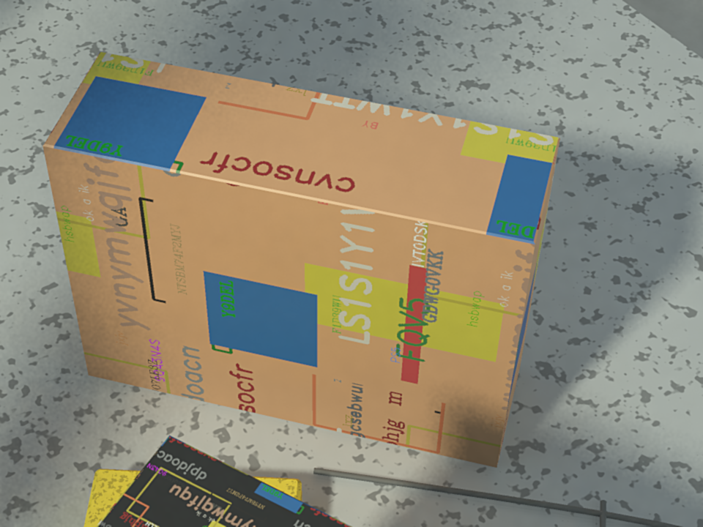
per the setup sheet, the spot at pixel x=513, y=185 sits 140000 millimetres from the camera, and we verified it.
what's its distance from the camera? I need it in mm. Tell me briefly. That 140000 millimetres doesn't fit this picture. I'd estimate 596 millimetres.
